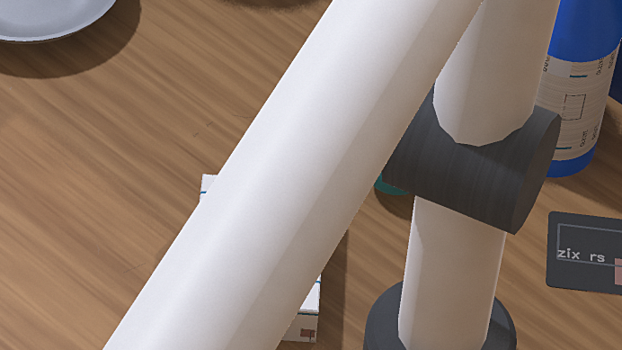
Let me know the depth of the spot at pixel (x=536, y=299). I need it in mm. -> 1071mm, roughly.
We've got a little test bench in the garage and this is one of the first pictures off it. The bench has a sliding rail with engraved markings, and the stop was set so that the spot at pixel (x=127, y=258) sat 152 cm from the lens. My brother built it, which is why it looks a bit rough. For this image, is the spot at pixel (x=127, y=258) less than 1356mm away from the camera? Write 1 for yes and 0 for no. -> 0
